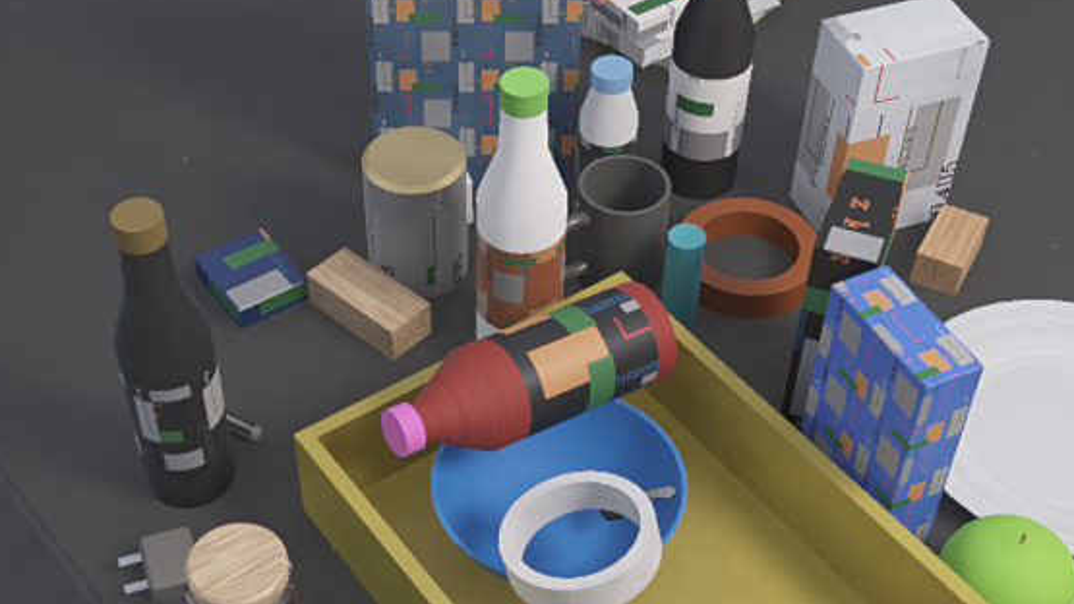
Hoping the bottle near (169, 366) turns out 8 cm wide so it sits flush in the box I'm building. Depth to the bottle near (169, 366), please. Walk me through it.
Actual size ≈ 5.8 cm
Edges: (116, 361), (211, 344)
Apparent size = √((211 - 116)² + (361 - 344)²) = 97 px
Focal length ≈ 1610 px
Depth = focal length · actual size / apparent size = 1610 · 5.8 / 97 = 96.3 cm
